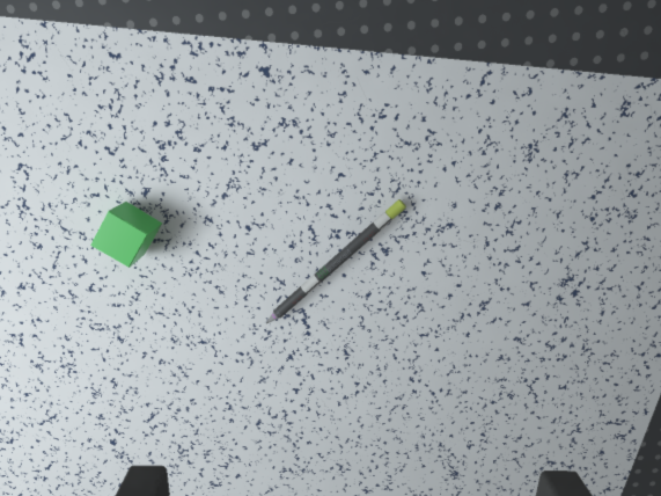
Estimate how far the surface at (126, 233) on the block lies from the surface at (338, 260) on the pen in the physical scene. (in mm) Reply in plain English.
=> Straight-line distance, the surface at (338, 260) on the pen to the surface at (126, 233) on the block: 137 mm.
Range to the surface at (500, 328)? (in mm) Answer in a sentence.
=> Relative to the camera, the surface at (500, 328) sits at a depth of 339 mm.
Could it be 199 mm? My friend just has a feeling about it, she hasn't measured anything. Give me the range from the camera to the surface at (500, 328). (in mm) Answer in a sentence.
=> The distance from the camera to the surface at (500, 328) is 339 mm.
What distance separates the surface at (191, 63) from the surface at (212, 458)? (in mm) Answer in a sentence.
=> The 3D distance between the surface at (191, 63) and the surface at (212, 458) comes to 303 mm.
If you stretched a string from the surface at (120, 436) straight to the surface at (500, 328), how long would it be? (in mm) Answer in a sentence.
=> From the surface at (120, 436) to the surface at (500, 328) it is 312 mm.
